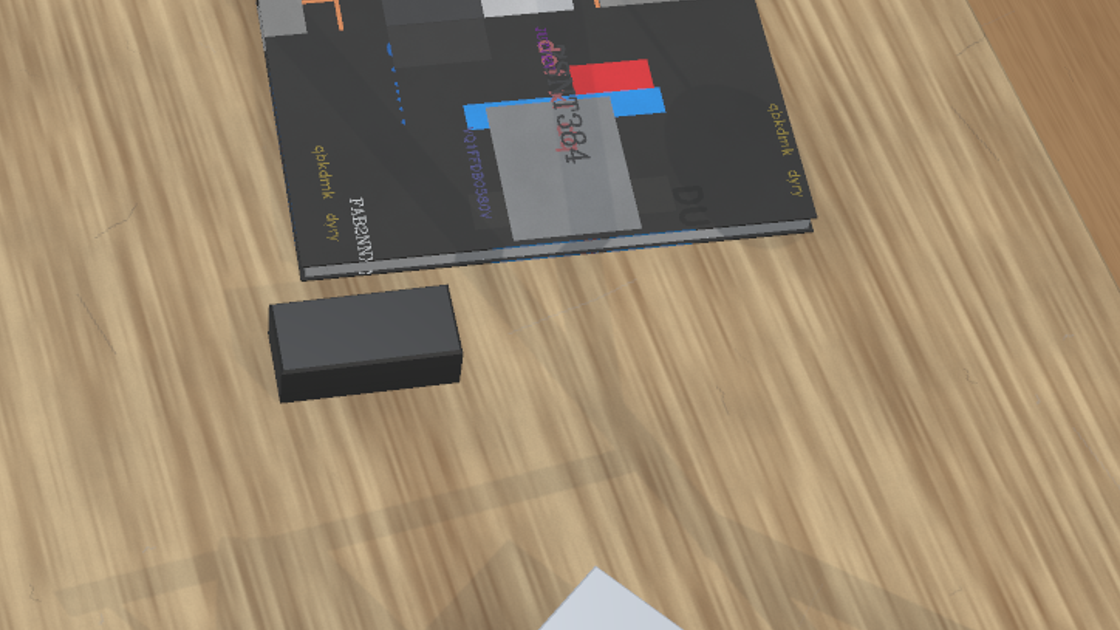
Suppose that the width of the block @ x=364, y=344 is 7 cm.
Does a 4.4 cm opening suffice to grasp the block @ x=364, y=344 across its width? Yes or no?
no

